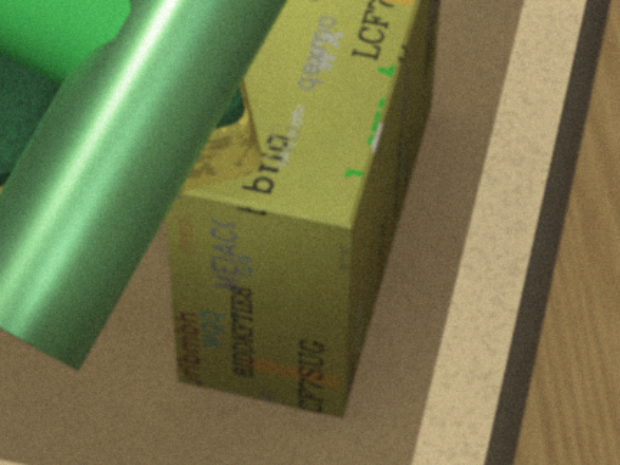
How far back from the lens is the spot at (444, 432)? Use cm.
27 centimeters
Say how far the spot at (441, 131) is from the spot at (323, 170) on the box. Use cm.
10 centimeters
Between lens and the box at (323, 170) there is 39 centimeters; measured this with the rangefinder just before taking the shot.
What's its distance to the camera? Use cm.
39 centimeters
